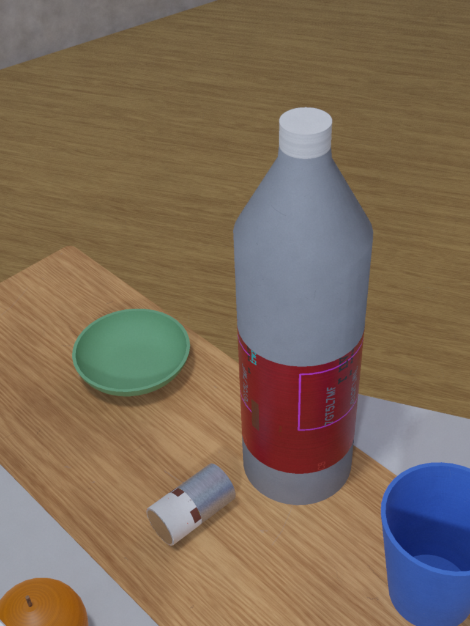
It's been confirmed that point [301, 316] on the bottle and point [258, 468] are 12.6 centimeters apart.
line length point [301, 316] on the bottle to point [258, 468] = 12.6 centimeters
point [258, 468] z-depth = 48.1 centimeters
